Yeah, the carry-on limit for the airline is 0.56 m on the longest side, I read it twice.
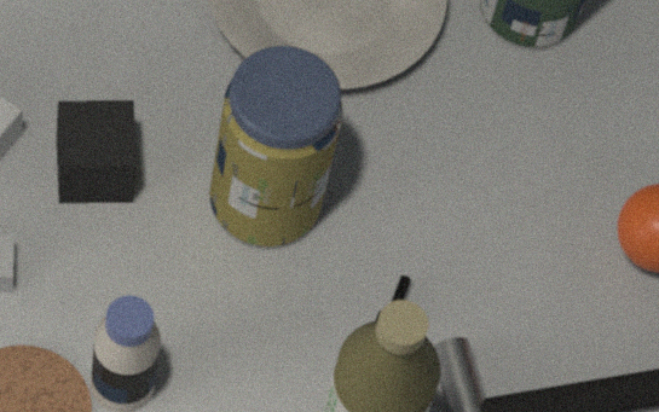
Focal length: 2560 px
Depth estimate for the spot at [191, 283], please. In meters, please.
The spot at [191, 283] sits about 1.74 m away.
